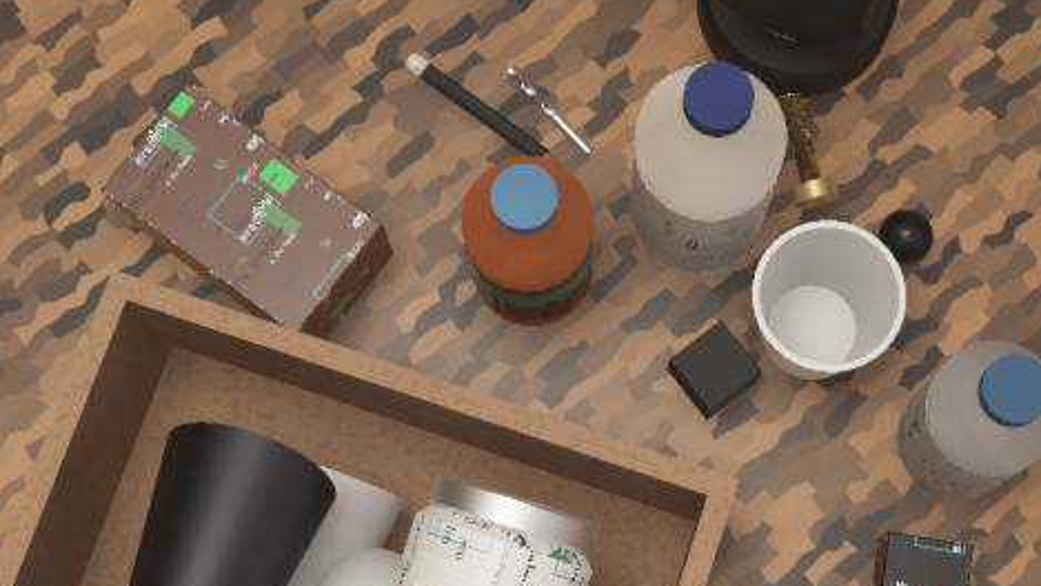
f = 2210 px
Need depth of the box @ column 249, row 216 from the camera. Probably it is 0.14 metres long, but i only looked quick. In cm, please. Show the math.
True span ≈ 13.1 cm
Endpoints: (143, 139), (356, 299)
Span in the image = √((356 − 143)² + (299 − 139)²) = 266 px
Distance = focal length × true span ÷ span in the image = 2210 × 13.1 ÷ 266 = 108.8 cm
